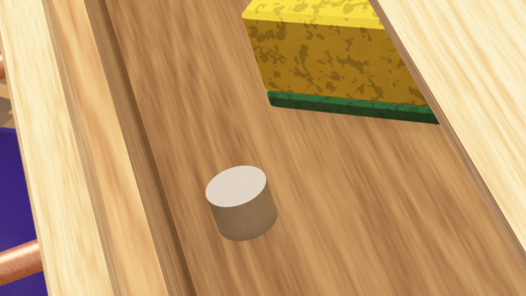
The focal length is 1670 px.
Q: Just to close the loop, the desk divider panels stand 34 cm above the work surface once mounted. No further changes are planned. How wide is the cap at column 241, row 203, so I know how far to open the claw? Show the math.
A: Distance ≈ 50.1 cm
Edges: (212, 213), (271, 192)
Apparent size = √((271 − 212)² + (213 − 192)²) = 63 px
Physical size = distance × apparent size / focal length = 50.1 × 63 / 1670 = 1.9 cm
